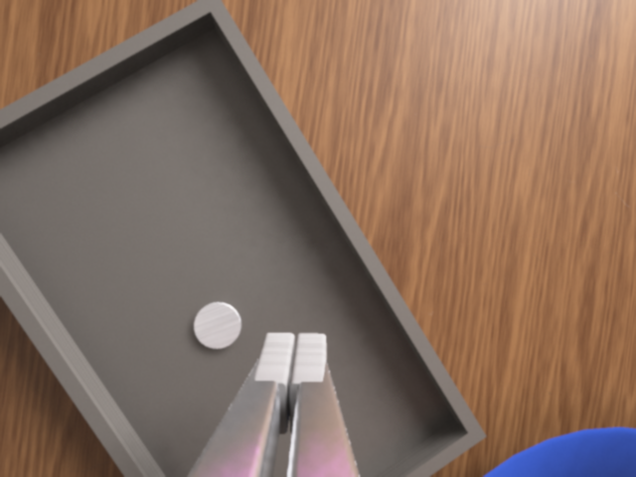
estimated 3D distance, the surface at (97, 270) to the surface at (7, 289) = 0.04 m
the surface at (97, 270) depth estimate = 0.19 m
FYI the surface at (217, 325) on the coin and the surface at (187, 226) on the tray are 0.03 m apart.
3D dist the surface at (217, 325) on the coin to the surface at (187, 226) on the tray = 0.03 m
